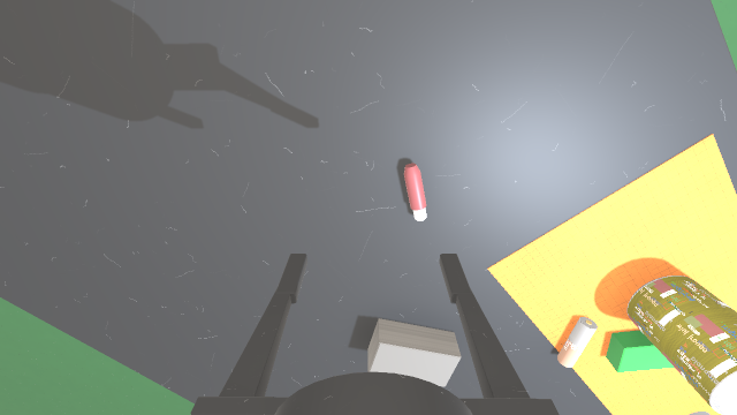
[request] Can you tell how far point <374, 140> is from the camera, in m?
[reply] 0.288m.
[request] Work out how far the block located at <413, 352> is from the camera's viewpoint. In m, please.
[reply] 0.357m.
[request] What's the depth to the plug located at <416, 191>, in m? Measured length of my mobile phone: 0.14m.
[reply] 0.294m.
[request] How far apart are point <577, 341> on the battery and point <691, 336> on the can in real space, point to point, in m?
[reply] 0.101m.
